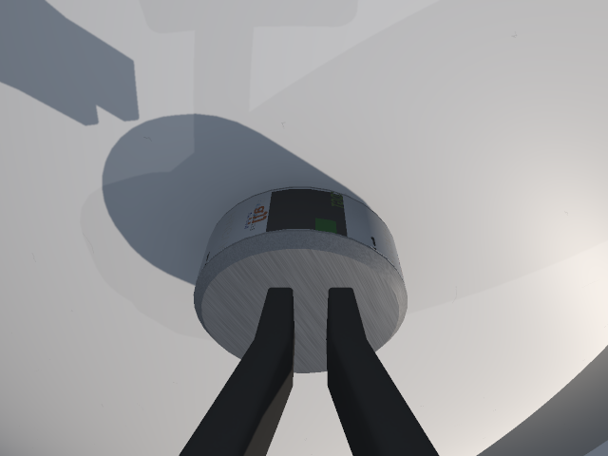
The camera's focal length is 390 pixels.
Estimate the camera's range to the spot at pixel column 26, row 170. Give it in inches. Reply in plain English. The z-distance from the camera to the spot at pixel column 26, row 170 is 5.7in.
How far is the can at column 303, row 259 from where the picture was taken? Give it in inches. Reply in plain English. The camera sees the can at column 303, row 259 at a depth of 4.9in.
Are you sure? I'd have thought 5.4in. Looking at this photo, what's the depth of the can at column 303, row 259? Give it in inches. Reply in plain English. The can at column 303, row 259 is at a depth of 4.9in.
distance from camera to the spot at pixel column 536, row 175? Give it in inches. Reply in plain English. The range from the camera to the spot at pixel column 536, row 175 is 5.6in.
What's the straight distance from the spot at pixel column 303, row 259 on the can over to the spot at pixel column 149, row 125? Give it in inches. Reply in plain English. Measured point to point, the spot at pixel column 303, row 259 on the can and the spot at pixel column 149, row 125 are 3in apart.
